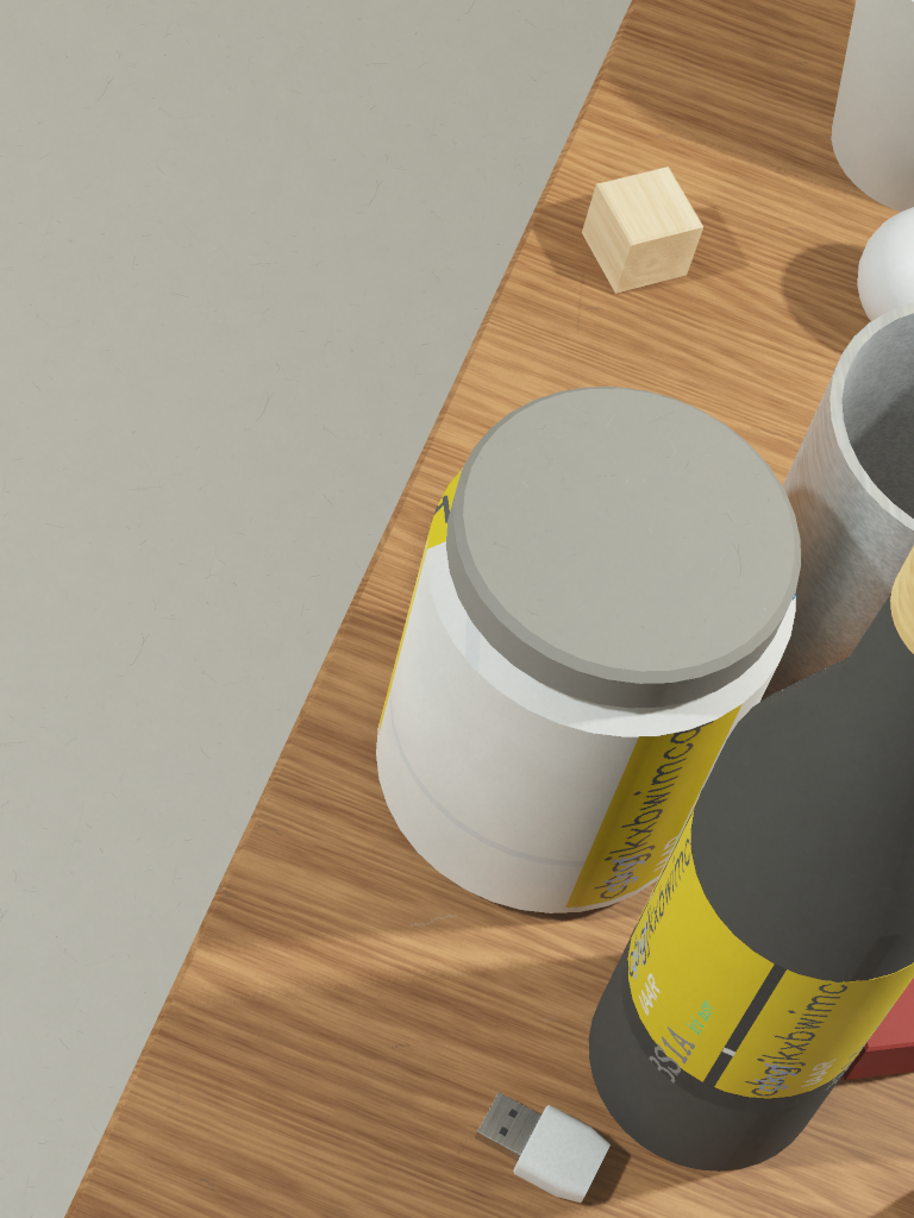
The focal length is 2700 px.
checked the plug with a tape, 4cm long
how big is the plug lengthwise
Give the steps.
Physical span = 4.0 cm (as stated)
Answer: 4.0 cm
